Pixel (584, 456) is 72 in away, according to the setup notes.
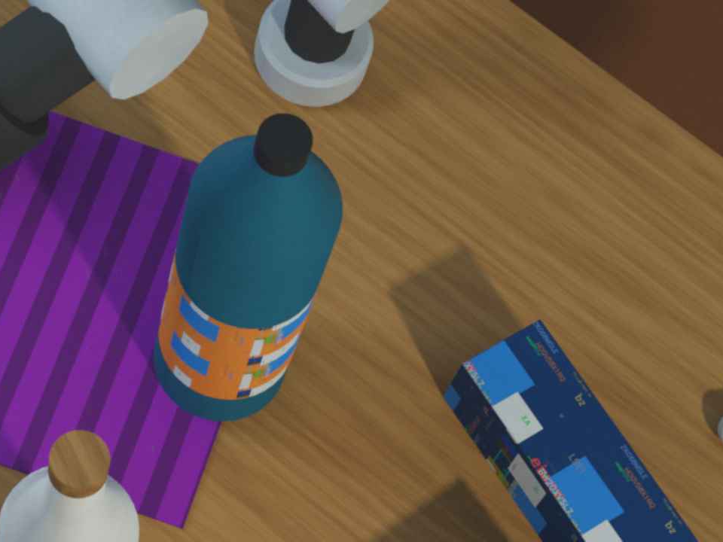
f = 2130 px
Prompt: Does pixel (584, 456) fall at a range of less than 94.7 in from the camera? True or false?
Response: true

